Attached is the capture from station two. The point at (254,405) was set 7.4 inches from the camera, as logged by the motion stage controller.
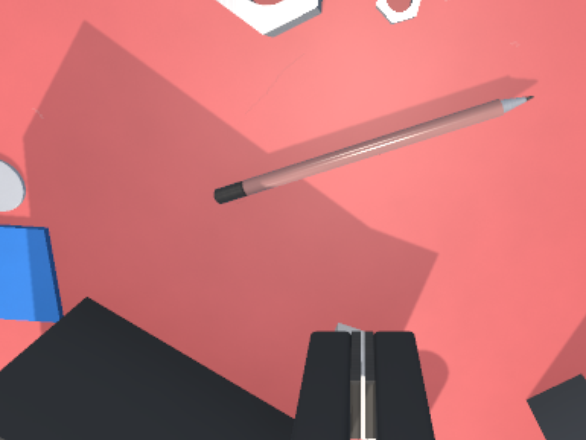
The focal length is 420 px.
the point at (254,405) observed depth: 7.4 inches.
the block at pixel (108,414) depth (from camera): 6 inches.
